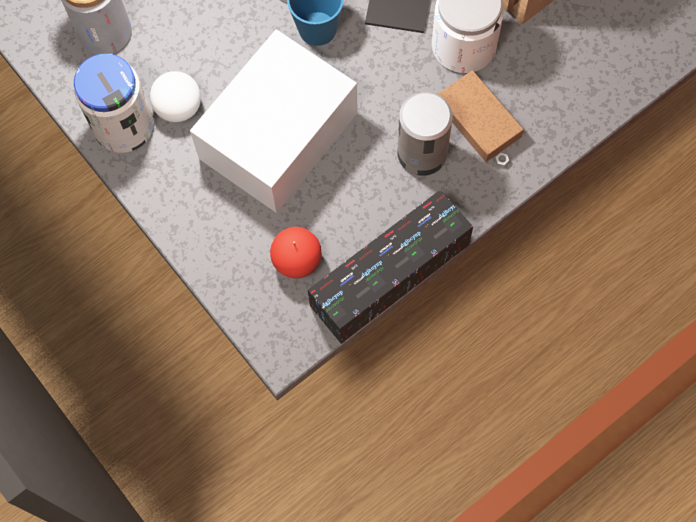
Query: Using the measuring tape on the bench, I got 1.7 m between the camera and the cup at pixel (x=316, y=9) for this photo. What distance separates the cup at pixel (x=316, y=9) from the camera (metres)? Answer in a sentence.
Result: The depth of the cup at pixel (x=316, y=9) is 1.7 m.
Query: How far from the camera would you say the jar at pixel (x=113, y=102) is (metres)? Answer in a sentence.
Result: In camera coordinates, the jar at pixel (x=113, y=102) has a depth of 1.52 m.
